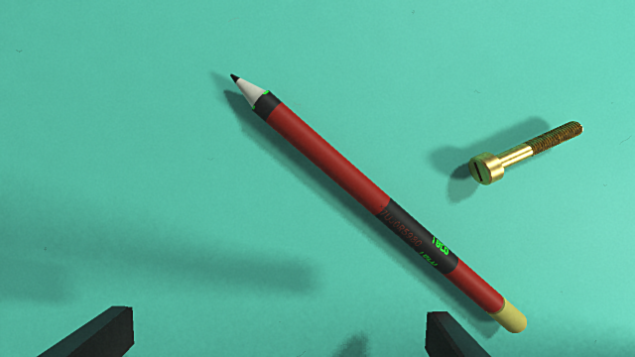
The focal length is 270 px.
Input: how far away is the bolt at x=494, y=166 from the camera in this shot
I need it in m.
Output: 0.092m.
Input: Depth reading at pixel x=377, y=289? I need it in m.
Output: It's roughly 0.105m from the lens.
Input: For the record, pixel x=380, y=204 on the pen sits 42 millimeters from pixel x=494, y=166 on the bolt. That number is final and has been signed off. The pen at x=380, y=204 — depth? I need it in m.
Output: The camera is 0.093m from the pen at x=380, y=204.
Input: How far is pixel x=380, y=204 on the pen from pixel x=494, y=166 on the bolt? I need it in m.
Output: From what you told me, 0.042m.
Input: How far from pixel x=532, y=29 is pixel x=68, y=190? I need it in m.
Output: Straight line: 0.181m.
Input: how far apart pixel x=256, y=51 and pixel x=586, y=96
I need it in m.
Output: 0.129m
